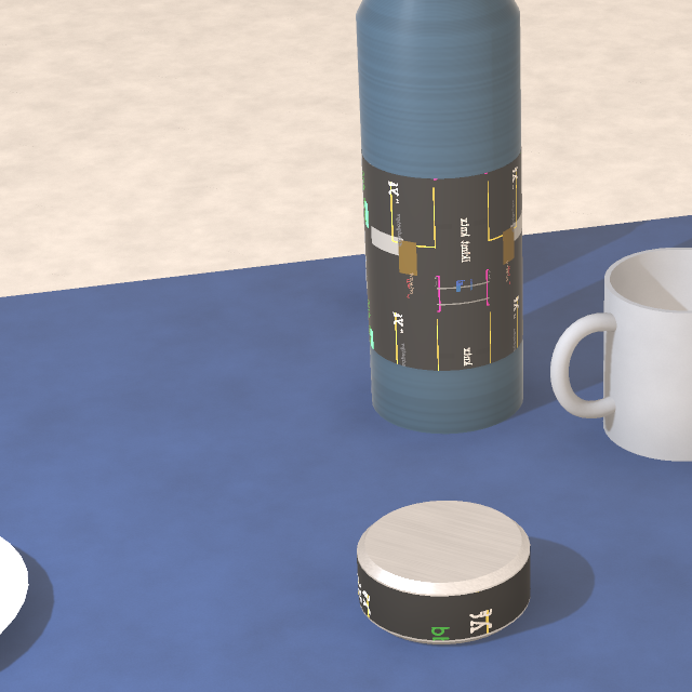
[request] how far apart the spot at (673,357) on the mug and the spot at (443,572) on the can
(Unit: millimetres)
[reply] Approx. 208mm
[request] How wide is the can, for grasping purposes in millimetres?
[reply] Approx. 83mm
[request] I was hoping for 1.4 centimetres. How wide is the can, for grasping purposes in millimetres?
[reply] Approx. 83mm
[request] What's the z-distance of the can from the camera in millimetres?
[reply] Approx. 1092mm
